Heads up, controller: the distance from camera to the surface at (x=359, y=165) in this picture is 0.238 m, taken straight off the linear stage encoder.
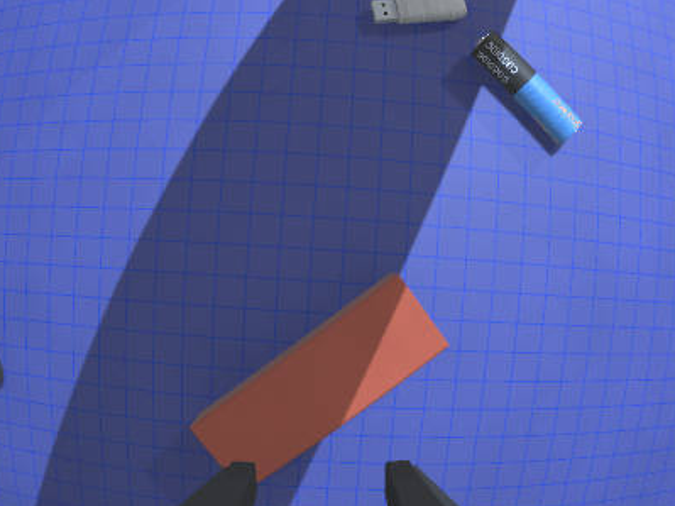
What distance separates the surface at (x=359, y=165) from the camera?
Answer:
The camera is 0.238 m from the surface at (x=359, y=165).
